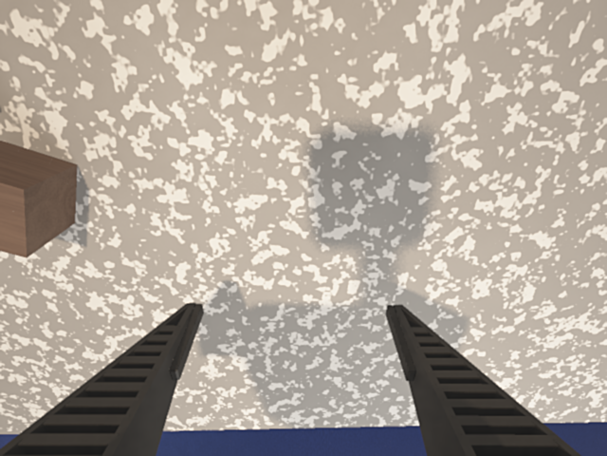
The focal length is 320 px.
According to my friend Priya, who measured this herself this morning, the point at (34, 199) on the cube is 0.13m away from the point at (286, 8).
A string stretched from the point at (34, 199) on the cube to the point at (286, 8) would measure 0.13m.
